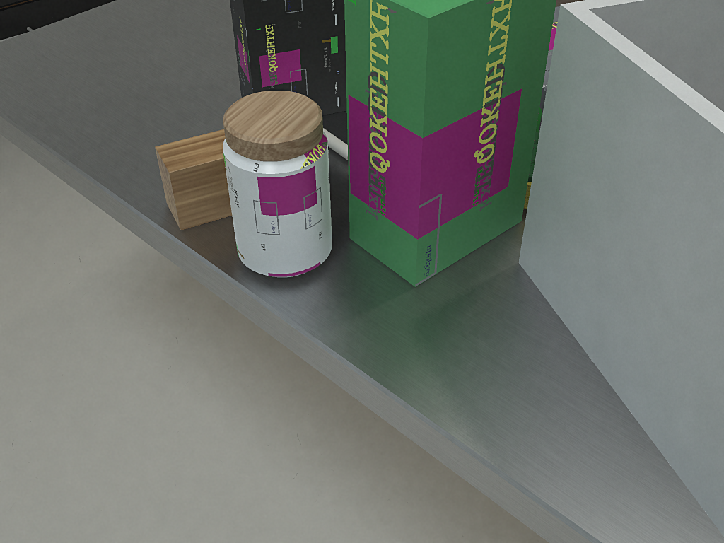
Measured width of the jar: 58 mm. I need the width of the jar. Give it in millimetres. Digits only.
58
